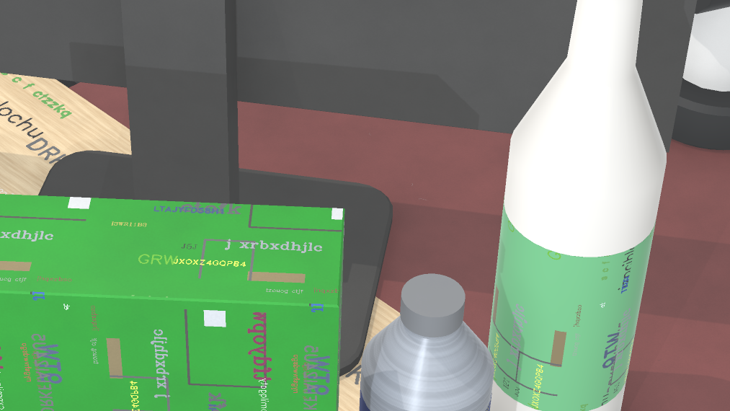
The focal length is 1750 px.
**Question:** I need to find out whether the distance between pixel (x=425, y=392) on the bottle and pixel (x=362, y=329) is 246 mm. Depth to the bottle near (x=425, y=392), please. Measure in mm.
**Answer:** ~821 mm

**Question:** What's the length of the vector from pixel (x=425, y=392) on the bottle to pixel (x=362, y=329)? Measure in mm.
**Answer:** ~184 mm

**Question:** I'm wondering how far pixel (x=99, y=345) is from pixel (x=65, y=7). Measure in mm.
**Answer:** ~261 mm

